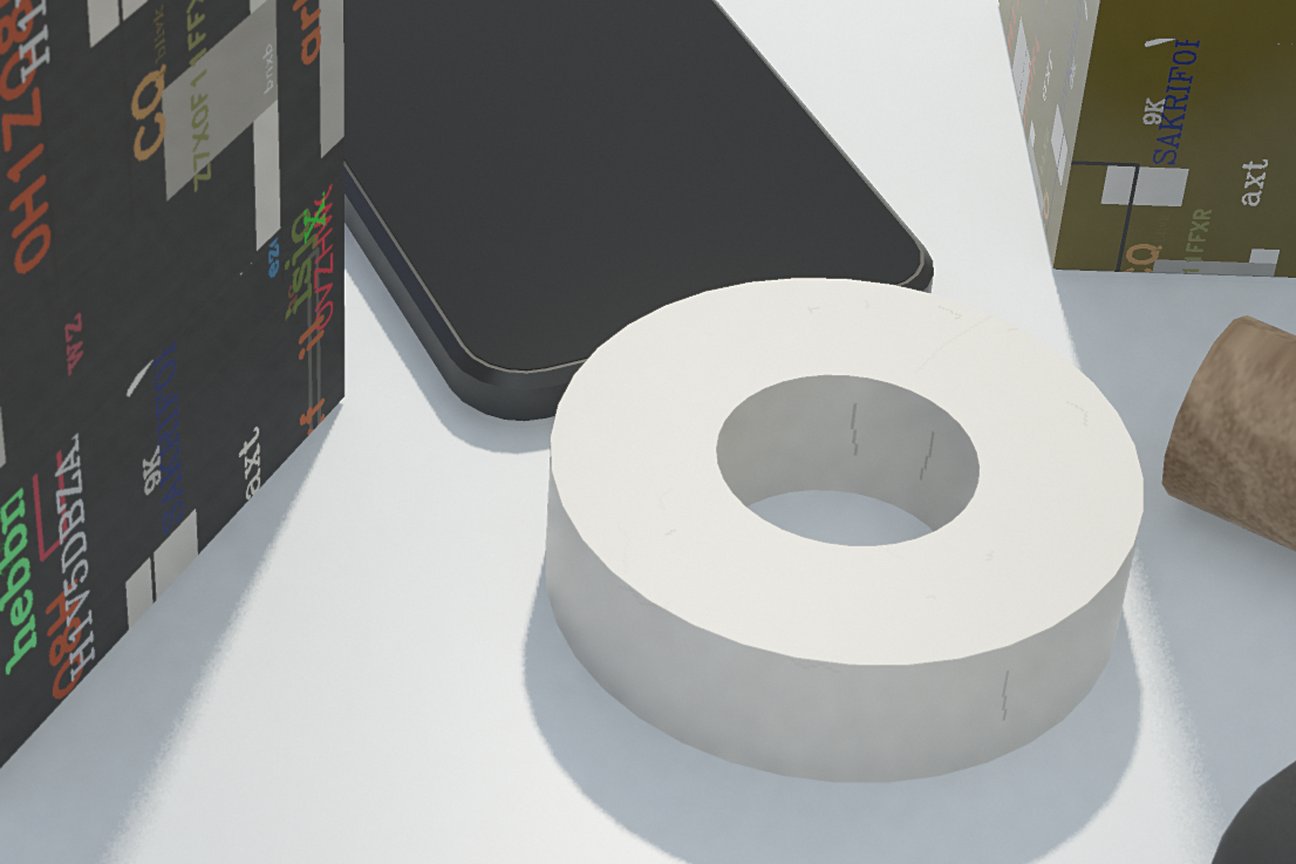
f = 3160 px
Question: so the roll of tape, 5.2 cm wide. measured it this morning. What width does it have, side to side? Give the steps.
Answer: Real size ≈ 5.2 cm (given)
Answer: 5.2 cm
